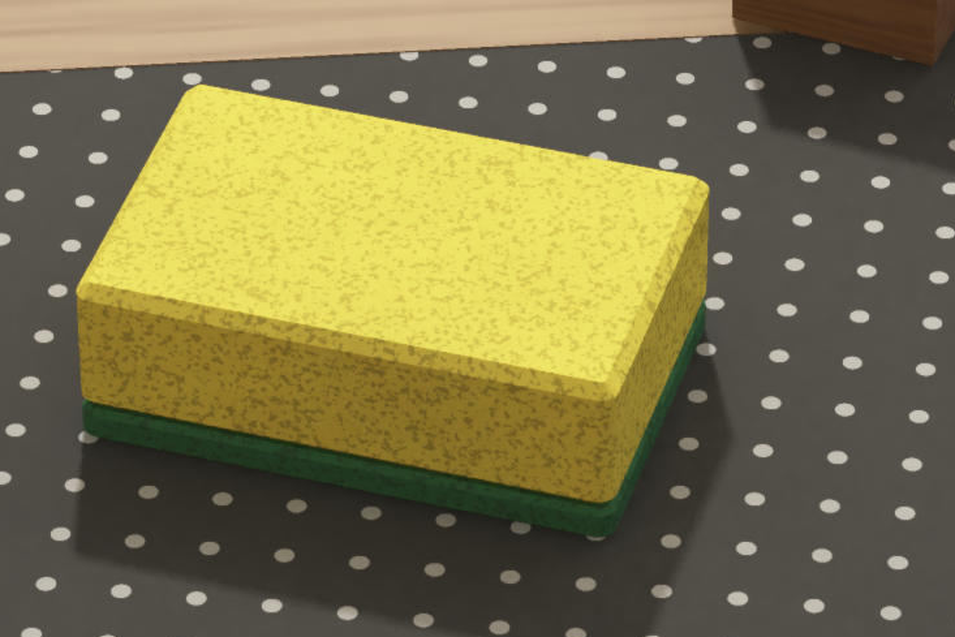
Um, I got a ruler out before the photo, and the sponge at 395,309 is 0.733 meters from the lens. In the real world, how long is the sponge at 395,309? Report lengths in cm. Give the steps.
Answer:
Depth ~ 73.3 cm, as given
Edges: (99, 248), (687, 365)
Size in pixels = sqrt((687 - 99)**2 + (365 - 248)**2) = 600 px
Focal length ~ 6620 px
True size = depth * size in pixels / focal length = 73.3 * 600 / 6620 = 6.6 cm
